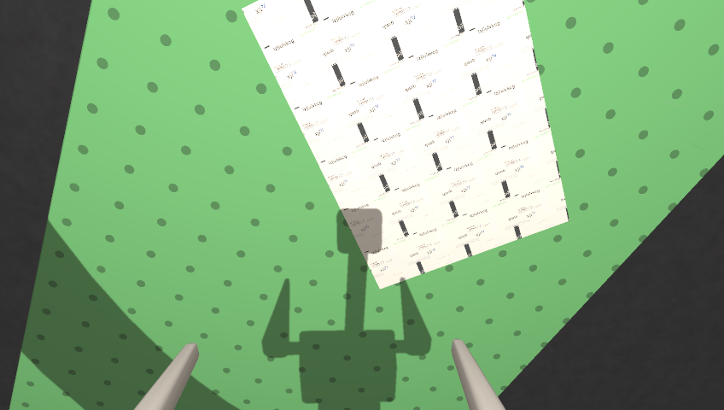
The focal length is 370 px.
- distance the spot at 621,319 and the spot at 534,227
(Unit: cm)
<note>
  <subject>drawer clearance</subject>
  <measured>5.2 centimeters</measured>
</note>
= 150.9
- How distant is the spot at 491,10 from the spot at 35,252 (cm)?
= 165.2
